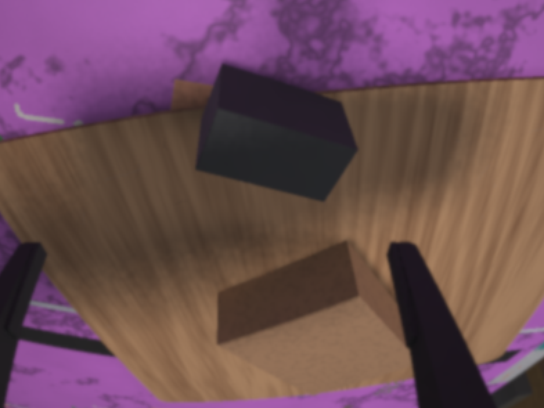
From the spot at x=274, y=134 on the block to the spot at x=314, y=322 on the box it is 10.9 centimeters.
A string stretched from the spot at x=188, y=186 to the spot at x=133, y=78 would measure 5.4 centimeters.
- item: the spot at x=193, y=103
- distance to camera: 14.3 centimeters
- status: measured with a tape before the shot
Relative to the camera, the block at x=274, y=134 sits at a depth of 11.8 centimeters.
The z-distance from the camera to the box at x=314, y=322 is 18.8 centimeters.
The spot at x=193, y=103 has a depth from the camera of 14.3 centimeters.
